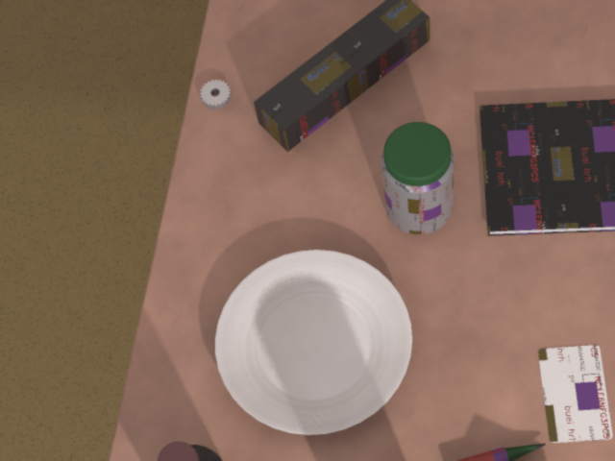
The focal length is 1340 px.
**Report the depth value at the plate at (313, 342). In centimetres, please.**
120

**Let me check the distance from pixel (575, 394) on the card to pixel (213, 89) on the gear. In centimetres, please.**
46

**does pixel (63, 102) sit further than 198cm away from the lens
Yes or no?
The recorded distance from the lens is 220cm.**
Yes.

